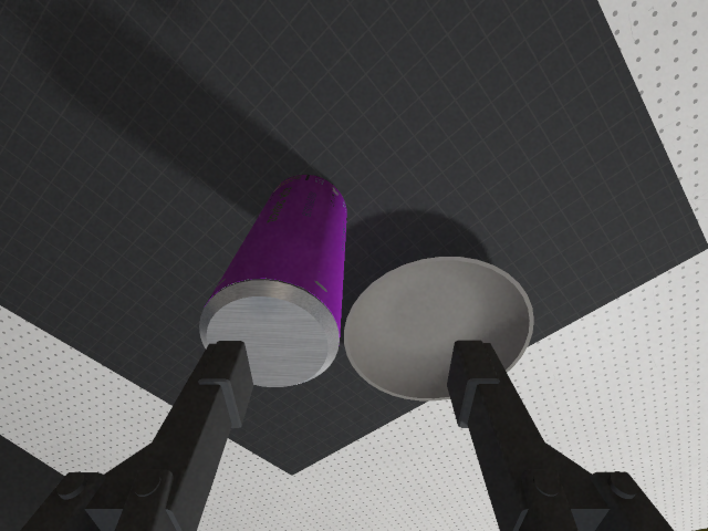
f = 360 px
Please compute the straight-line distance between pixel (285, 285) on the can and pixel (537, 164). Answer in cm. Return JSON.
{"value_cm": 19.2}

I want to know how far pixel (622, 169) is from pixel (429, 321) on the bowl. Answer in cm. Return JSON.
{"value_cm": 16.6}

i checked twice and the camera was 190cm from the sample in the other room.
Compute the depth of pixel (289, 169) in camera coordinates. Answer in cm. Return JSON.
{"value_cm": 23.6}

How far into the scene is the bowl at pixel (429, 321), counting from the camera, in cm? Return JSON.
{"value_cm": 29.4}

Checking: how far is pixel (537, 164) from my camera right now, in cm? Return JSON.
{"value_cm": 23.3}

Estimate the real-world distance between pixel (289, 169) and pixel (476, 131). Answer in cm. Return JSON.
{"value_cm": 12}

